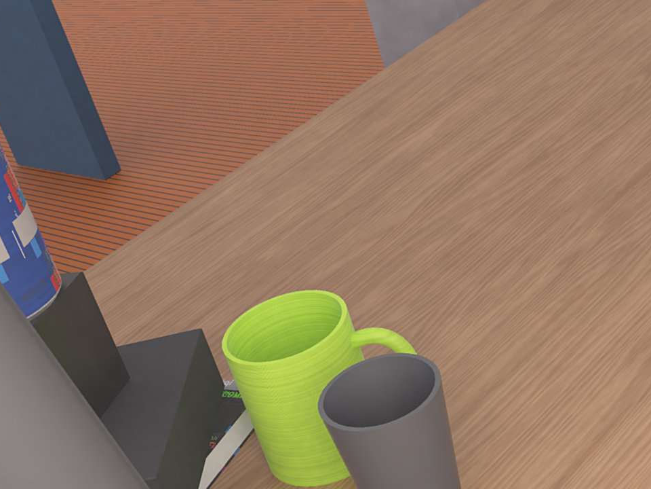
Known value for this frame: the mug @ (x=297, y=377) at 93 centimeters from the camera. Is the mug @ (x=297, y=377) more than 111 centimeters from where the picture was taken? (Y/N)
N
